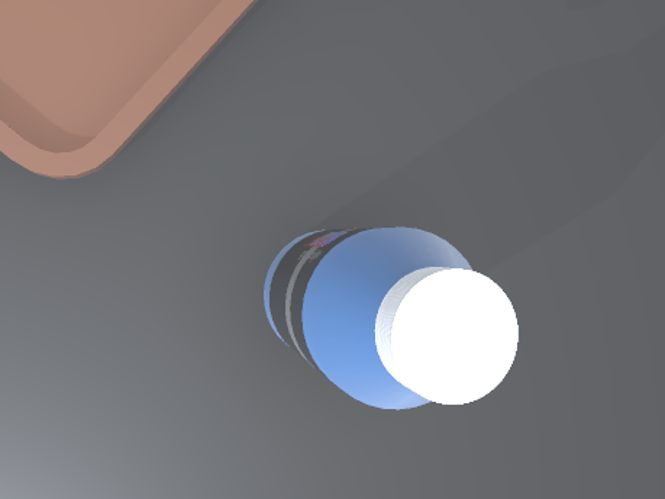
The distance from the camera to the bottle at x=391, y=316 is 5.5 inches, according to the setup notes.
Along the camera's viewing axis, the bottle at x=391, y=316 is 5.5 inches out.
